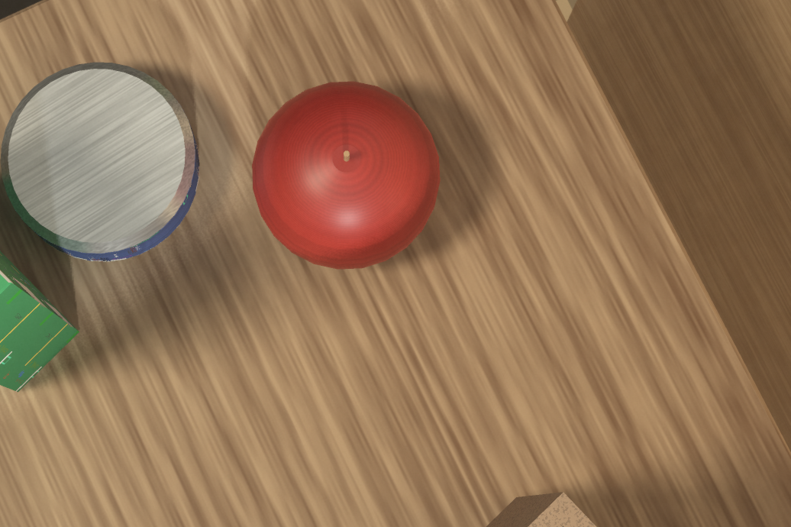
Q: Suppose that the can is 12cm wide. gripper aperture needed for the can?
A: 12cm.
